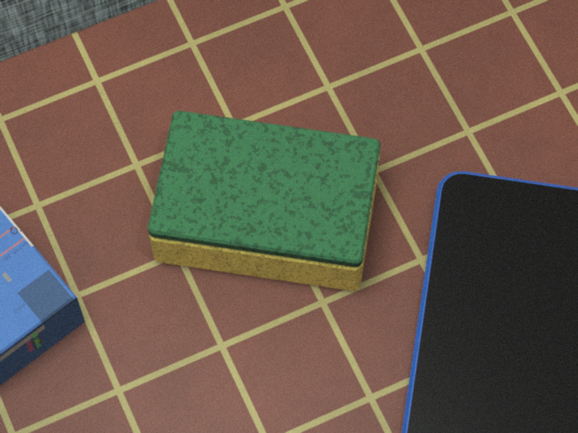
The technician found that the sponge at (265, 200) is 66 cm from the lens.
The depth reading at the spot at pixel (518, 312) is 66 cm.
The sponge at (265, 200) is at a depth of 66 cm.
